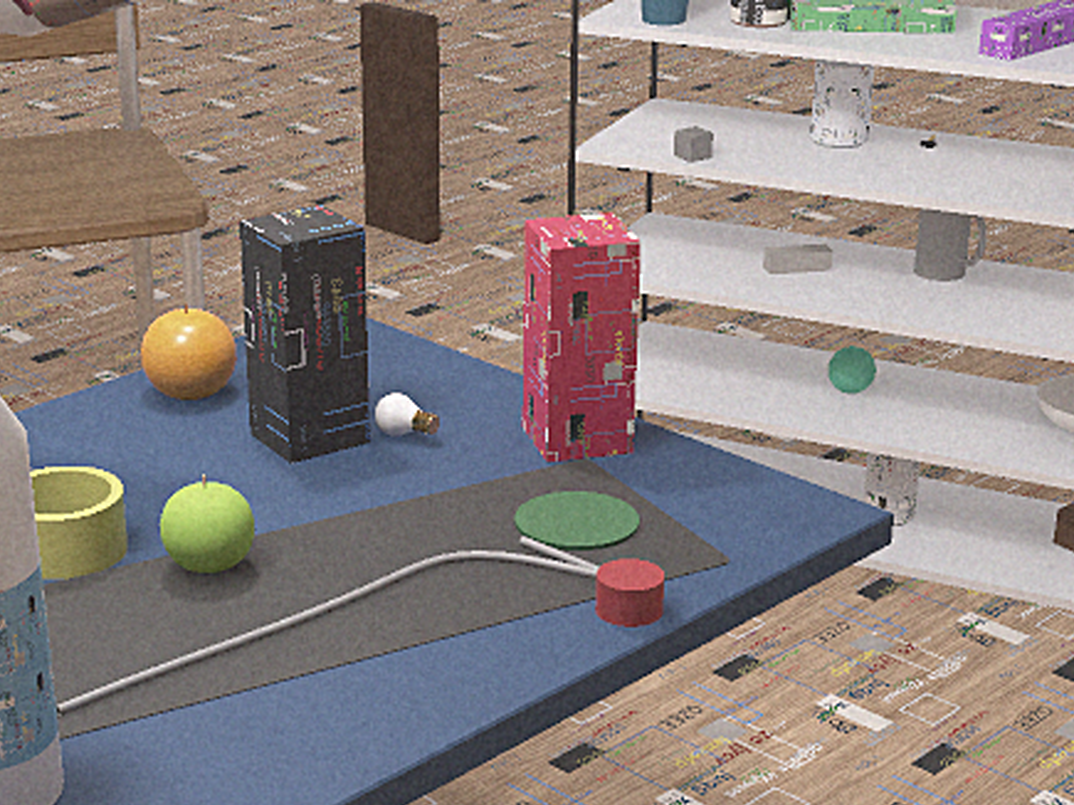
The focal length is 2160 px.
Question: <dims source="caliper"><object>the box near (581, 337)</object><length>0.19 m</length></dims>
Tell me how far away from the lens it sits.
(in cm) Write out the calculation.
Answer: Real span ≈ 19.0 cm (your figure)
Edge pixels: (582, 216), (582, 458)
Span in pixels = 458 - 216 = 242 px
Depth = focal length * real span / span in pixels = 2160 * 19.0 / 242 = 169.6 cm
